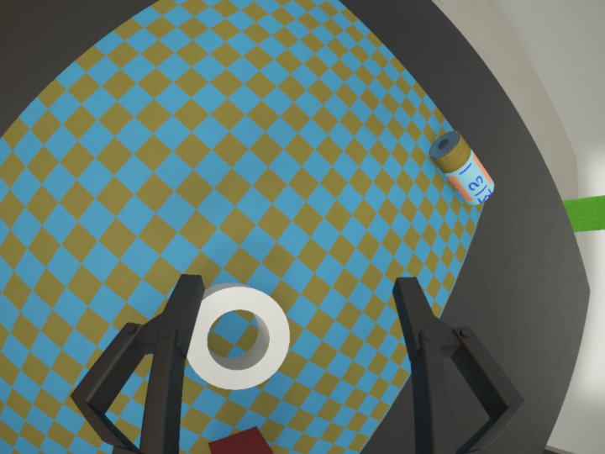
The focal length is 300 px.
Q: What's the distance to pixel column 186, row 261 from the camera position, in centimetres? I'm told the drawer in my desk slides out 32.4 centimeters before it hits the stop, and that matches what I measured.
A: 14.6 centimeters
